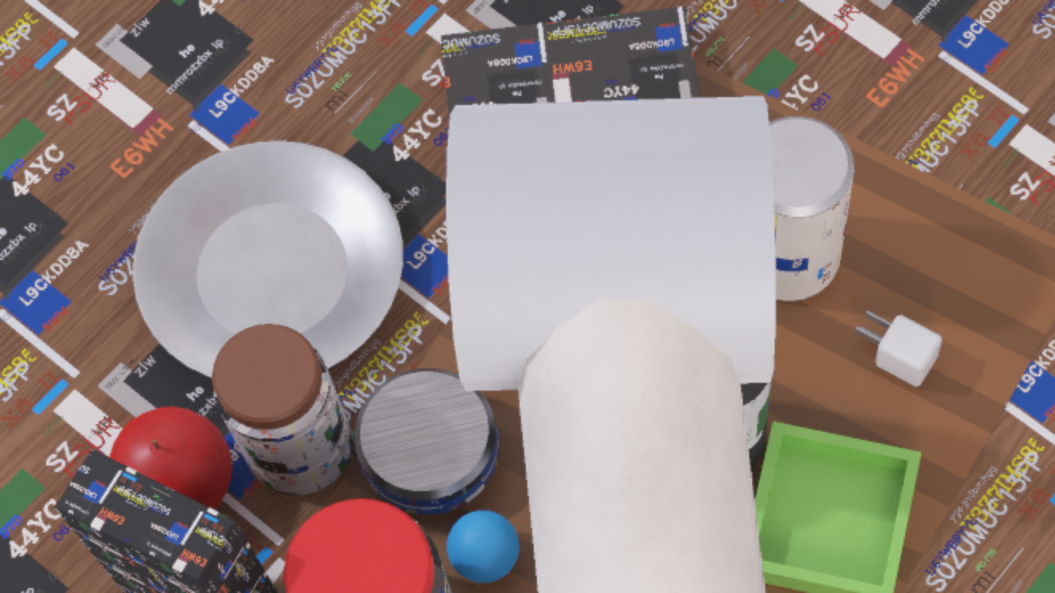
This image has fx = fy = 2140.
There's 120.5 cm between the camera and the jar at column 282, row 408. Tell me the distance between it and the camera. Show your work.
Depth = 120.5 cm (from the question)
So the depth is 120.5 cm.
